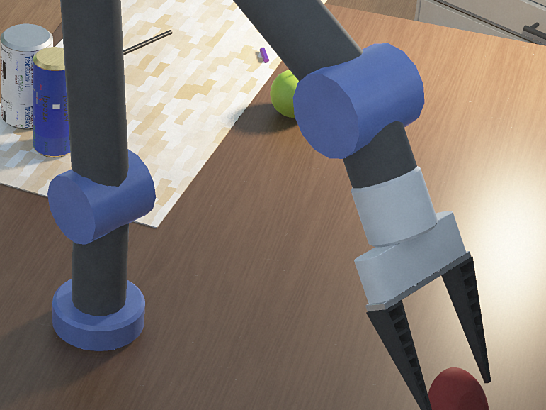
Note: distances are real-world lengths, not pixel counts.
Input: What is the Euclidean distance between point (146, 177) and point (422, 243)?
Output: 0.4 m
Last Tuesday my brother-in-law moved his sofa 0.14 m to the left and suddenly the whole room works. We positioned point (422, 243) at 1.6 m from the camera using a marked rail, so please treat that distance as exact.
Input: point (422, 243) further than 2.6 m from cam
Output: no
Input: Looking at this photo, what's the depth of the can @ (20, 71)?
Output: 2.3 m
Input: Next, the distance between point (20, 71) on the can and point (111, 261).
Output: 0.4 m
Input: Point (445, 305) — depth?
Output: 2.1 m
